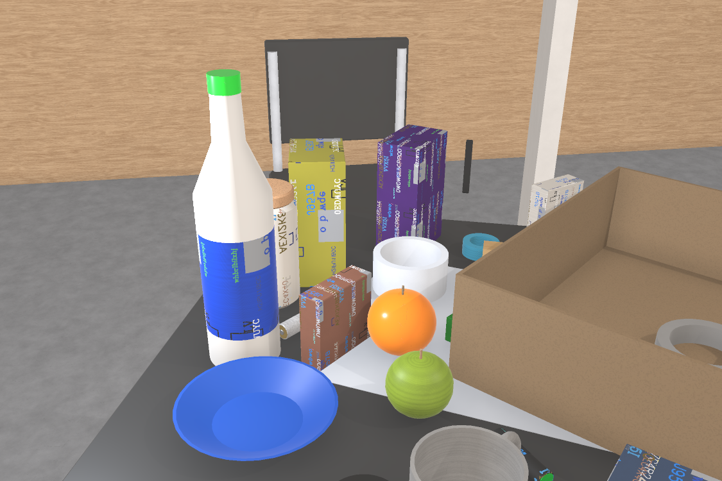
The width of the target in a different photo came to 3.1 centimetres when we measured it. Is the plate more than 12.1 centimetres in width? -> yes
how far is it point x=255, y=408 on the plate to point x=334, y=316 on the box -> 12.3 centimetres
